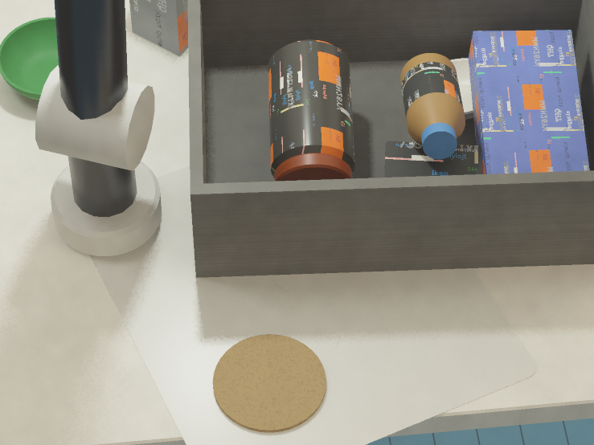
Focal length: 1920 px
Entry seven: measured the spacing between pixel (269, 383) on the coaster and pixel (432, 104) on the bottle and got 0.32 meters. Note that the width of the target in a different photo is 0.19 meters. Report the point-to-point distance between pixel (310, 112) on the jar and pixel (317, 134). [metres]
0.03 meters
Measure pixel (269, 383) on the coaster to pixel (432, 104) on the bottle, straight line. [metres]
0.32 meters
